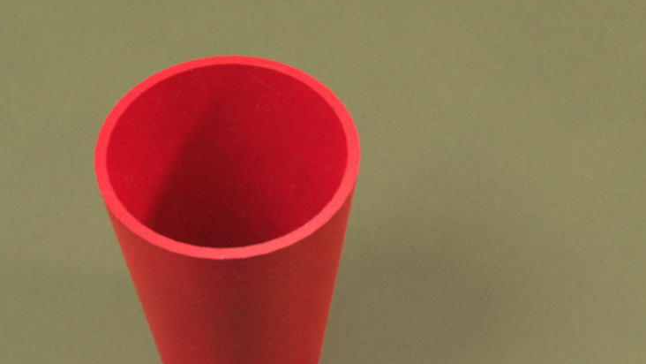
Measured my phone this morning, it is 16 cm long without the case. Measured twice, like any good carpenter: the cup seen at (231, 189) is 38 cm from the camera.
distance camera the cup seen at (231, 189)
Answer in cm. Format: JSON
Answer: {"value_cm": 38}
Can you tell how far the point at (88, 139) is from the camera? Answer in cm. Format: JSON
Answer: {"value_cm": 44.2}
